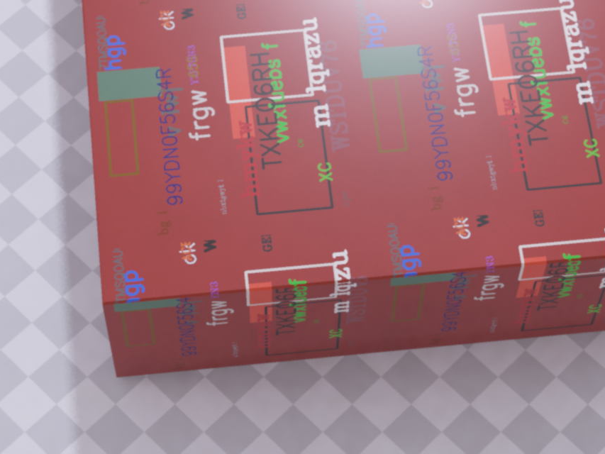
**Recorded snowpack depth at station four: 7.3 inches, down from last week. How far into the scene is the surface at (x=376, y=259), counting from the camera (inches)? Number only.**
26.4

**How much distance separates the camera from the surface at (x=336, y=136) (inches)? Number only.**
27.3

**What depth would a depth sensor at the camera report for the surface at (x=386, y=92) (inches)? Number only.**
27.6

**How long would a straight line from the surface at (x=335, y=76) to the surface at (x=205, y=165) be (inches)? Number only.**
2.3

